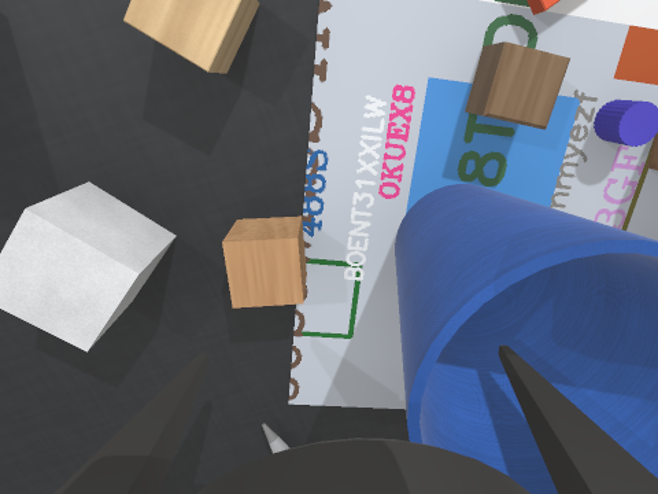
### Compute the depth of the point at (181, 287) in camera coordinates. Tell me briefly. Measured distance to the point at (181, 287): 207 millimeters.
207 millimeters.

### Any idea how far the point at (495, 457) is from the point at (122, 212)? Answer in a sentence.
It comes to 169 millimeters.

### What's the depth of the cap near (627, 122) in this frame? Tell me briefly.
160 millimeters.

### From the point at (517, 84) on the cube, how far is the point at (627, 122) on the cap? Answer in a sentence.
I get 53 millimeters.

